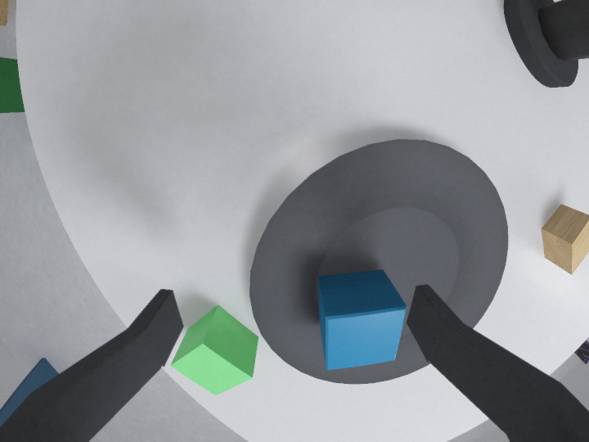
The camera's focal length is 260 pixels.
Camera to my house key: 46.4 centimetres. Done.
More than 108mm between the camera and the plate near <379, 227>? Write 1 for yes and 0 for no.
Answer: 1
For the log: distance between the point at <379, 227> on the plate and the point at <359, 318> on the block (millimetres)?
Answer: 57mm
